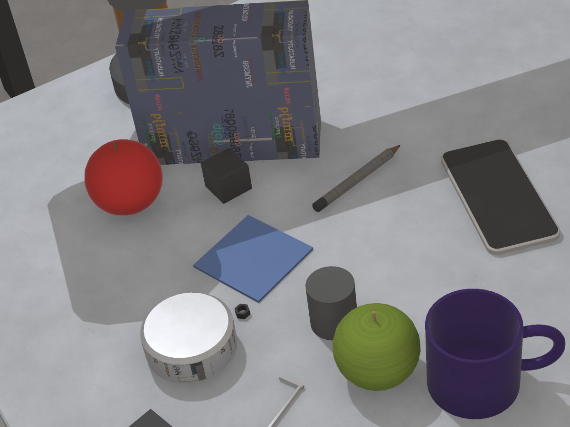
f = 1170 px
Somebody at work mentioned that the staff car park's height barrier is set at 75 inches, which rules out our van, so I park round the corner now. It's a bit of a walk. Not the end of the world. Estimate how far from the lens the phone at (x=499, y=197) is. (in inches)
About 46 inches
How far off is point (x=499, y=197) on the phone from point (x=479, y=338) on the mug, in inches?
About 7 inches
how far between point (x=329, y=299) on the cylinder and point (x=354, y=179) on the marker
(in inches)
About 8 inches
